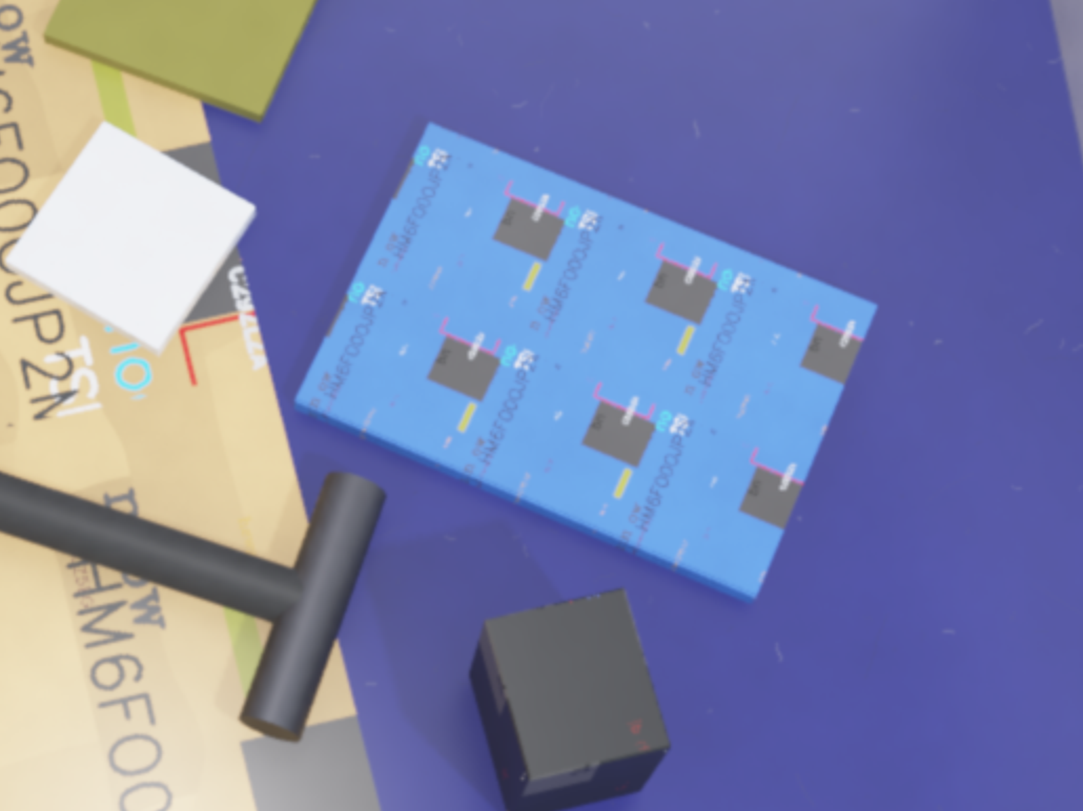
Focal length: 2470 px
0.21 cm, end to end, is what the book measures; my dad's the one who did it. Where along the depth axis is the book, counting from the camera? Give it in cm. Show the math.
0.21 cm can't be right, so I'll go by the picture.
Physical size ≈ 20.8 cm
Opposite edges: (360, 265), (814, 455)
Size in pixels = √((814 - 360)² + (455 - 265)²) = 492 px
Distance from the camera = focal length · physical size / size in pixels = 2470 · 20.8 / 492 = 104.4 cm
